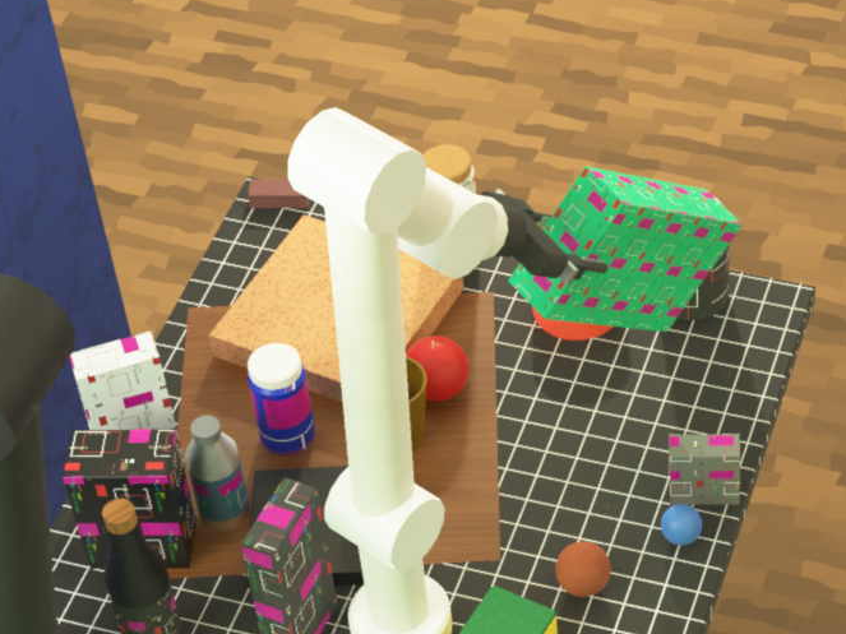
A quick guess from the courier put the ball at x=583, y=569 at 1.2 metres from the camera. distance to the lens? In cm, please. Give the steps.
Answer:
True span ≈ 5.4 cm
Endpoints: (559, 581), (606, 557)
Span in pixels = √((606 − 559)² + (581 − 557)²) = 53 px
Focal length ≈ 2450 px
Distance = focal length × true span ÷ span in pixels = 2450 × 5.4 ÷ 53 = 249.6 cm
